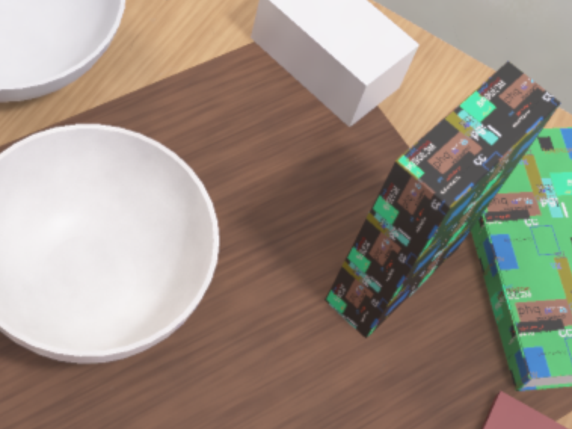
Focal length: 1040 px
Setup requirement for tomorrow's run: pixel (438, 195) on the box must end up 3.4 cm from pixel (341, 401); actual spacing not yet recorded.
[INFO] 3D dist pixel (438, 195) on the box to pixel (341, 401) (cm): 18.9
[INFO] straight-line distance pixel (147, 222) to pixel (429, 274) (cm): 19.4
